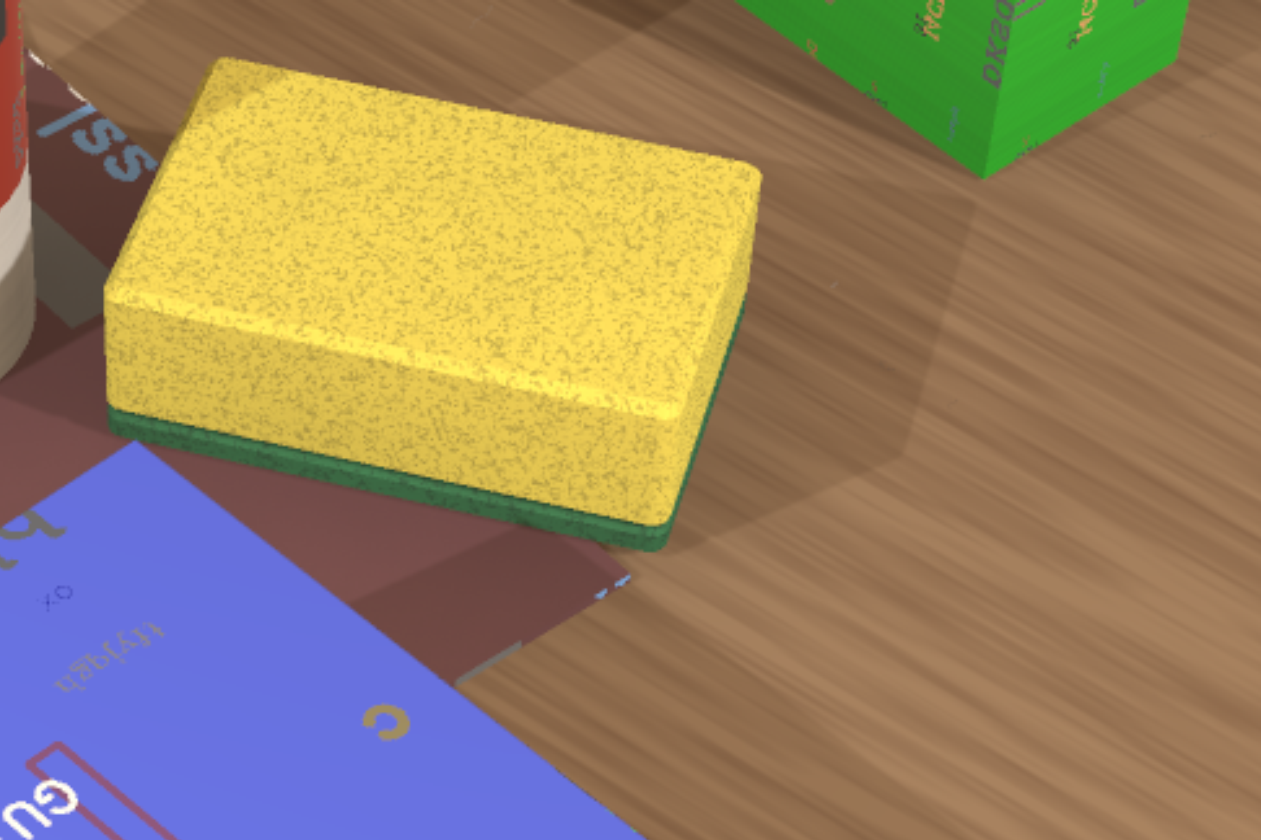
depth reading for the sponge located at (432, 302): 76.4 centimeters
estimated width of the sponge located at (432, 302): 7.6 centimeters
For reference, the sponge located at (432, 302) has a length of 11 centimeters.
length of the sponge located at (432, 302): 11 centimeters
